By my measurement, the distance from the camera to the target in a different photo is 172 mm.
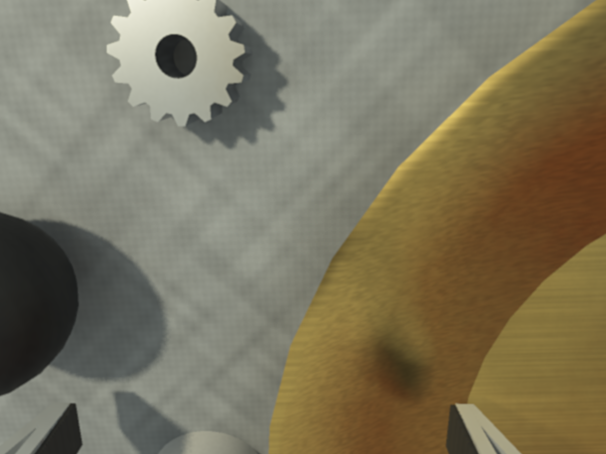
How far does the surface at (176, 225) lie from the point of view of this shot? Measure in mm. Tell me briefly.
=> The depth of the surface at (176, 225) is 122 mm.
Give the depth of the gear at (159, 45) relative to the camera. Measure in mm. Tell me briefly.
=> The depth of the gear at (159, 45) is 96 mm.
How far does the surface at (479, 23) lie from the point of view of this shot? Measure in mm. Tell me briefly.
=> The depth of the surface at (479, 23) is 106 mm.
